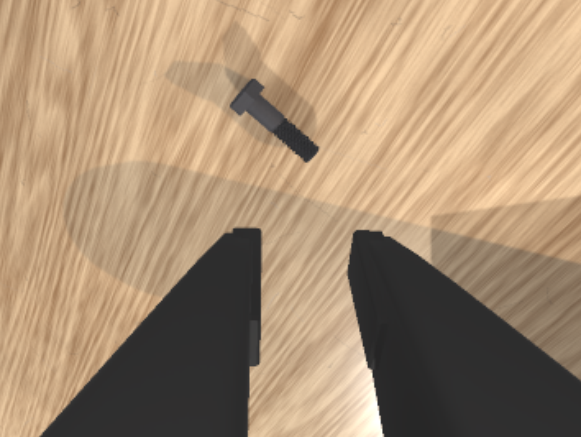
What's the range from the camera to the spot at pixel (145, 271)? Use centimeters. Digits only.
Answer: 23.3
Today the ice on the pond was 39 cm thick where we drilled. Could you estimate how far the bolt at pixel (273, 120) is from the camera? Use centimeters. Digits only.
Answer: 17.4
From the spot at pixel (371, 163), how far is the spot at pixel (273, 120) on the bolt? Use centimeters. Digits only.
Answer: 4.1
